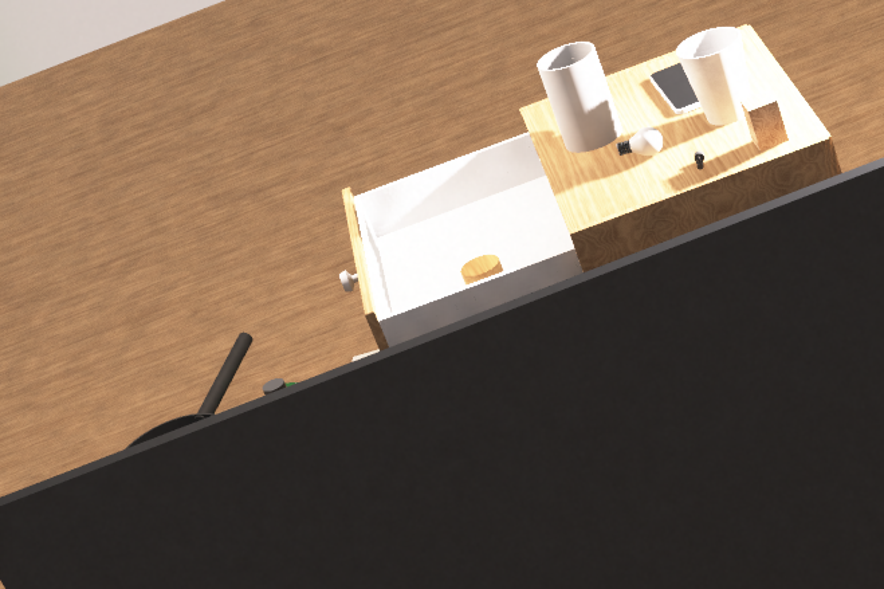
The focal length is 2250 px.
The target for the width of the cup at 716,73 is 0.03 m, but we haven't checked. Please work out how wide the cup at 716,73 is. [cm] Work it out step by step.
Distance ≈ 270.2 cm
Edges: (691, 83), (746, 69)
Apparent size = √((746 - 691)² + (83 - 69)²) = 57 px
True size = distance · apparent size / focal length = 270.2 · 57 / 2250 = 6.8 cm
